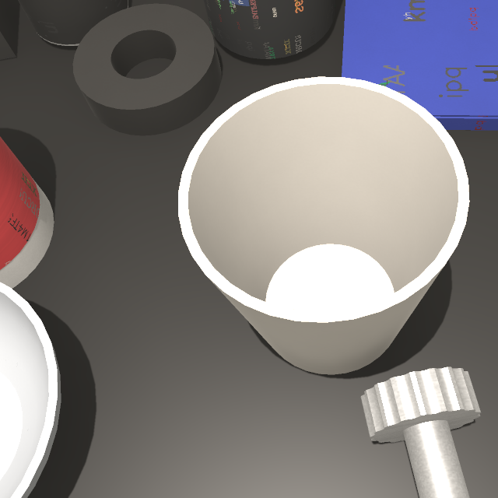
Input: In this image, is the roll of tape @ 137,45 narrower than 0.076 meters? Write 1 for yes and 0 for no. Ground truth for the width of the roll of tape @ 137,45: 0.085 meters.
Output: 0
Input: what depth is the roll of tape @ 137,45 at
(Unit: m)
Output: 0.411 meters
